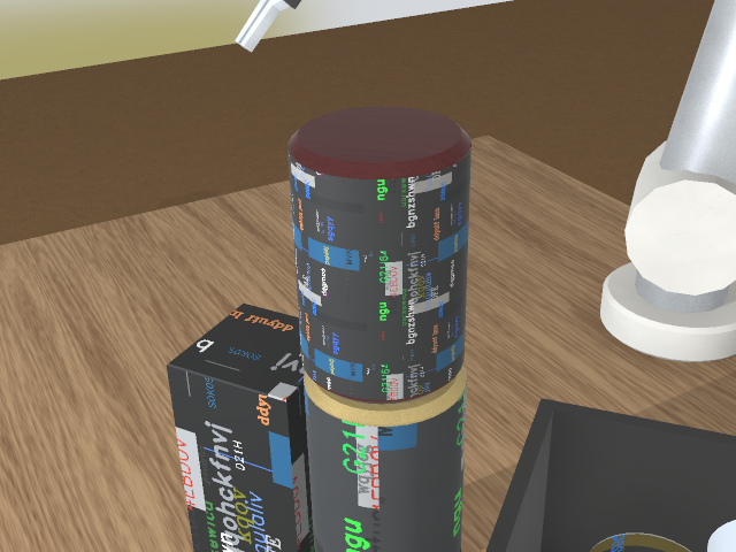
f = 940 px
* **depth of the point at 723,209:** 74.9 centimeters
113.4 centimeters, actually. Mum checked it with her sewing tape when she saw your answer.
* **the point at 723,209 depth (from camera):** 113.4 centimeters
